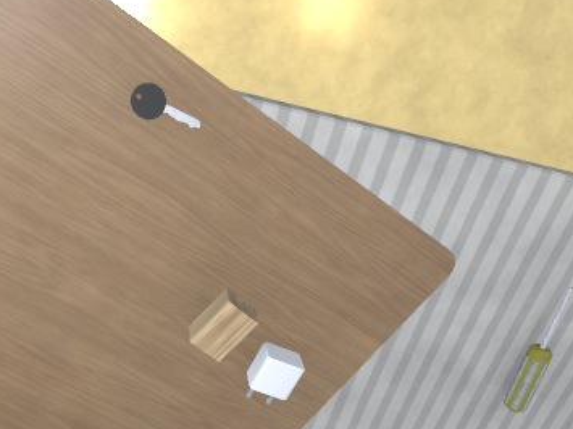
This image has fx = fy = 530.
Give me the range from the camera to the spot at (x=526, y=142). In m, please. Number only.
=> 1.444
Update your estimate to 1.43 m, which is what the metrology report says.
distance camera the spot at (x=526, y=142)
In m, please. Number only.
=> 1.43
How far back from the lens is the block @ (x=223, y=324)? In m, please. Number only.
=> 0.401
